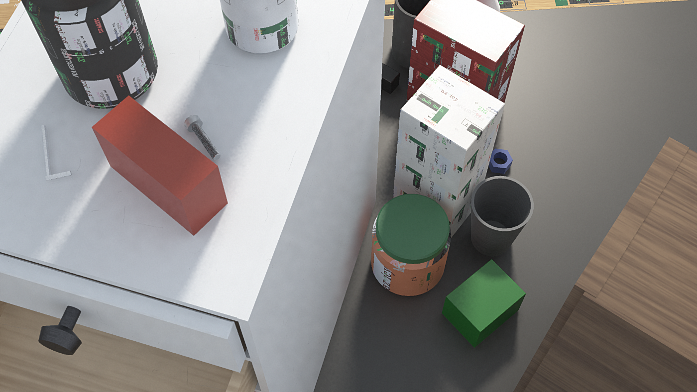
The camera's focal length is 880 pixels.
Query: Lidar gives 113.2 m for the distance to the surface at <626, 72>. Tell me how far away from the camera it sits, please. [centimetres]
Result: It looks closer to 113.2 centimeters, so I'd double-check that 113.2 m.
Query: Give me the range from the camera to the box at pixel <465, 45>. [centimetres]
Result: 95.6 centimeters
